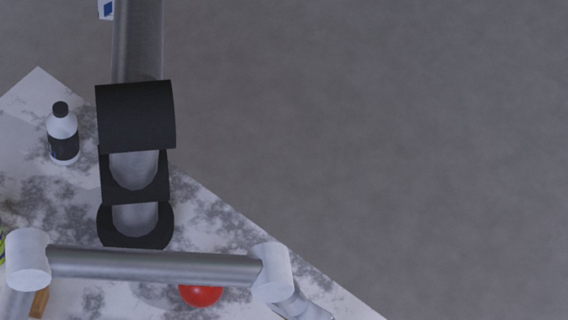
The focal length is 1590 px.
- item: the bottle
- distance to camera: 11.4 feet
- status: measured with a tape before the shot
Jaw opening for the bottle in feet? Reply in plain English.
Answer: 0.2 feet wide.
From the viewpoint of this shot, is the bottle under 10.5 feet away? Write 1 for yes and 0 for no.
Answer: 0
